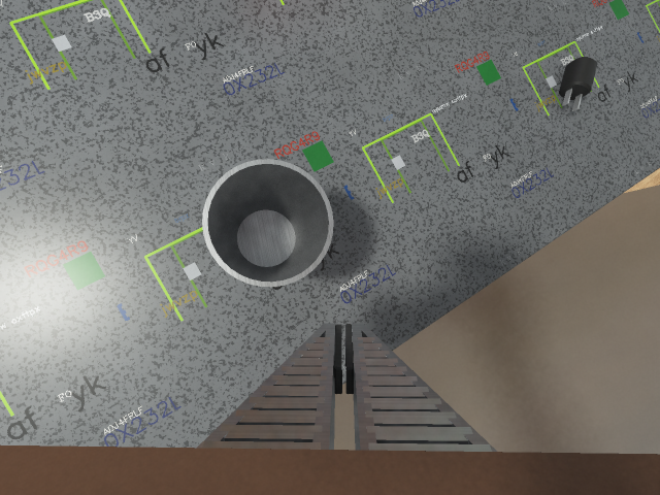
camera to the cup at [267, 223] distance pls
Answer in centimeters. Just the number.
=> 28.1
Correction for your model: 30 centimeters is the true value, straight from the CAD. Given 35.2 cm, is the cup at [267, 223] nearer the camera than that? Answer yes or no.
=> yes
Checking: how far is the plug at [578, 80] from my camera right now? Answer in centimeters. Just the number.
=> 36.2
